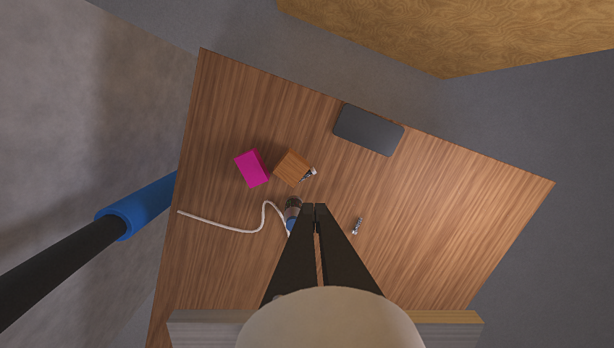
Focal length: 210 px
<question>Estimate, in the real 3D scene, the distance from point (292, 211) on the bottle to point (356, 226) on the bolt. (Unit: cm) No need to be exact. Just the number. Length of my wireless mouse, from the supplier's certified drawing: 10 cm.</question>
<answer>19</answer>
